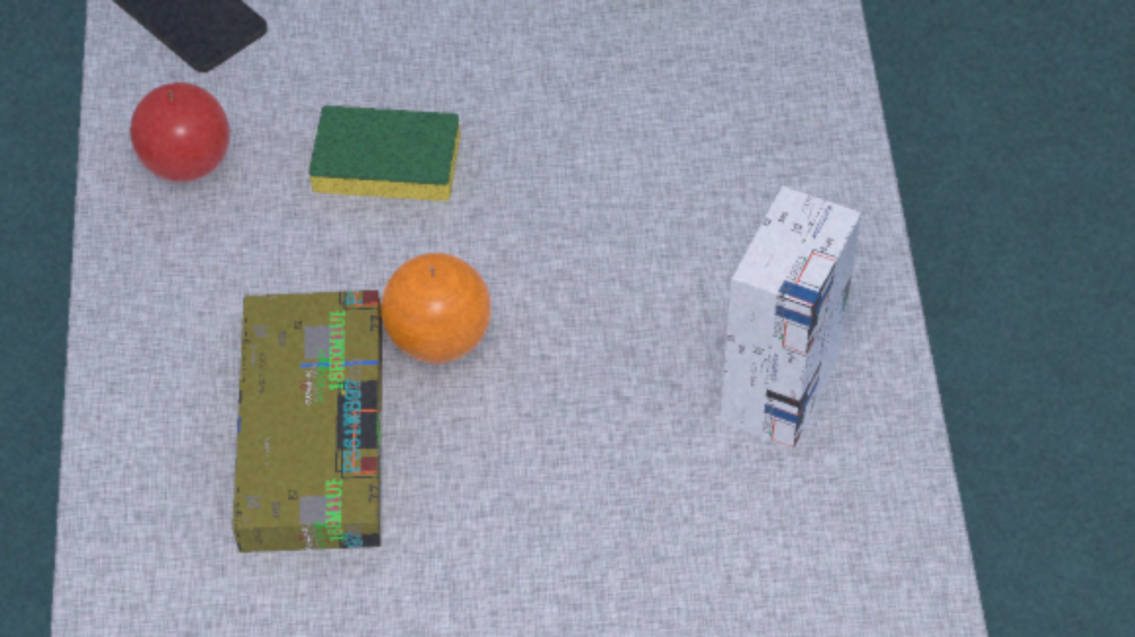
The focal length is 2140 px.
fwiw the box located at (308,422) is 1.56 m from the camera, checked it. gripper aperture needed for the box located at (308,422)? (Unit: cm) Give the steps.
Depth: about 156.0 cm (as stated)
Endpoints: (238, 421), (381, 421)
Size in pixels = 381 - 238 = 143 px
Physical size = depth * size in pixels / focal length = 156.0 * 143 / 2140 = 10.4 cm
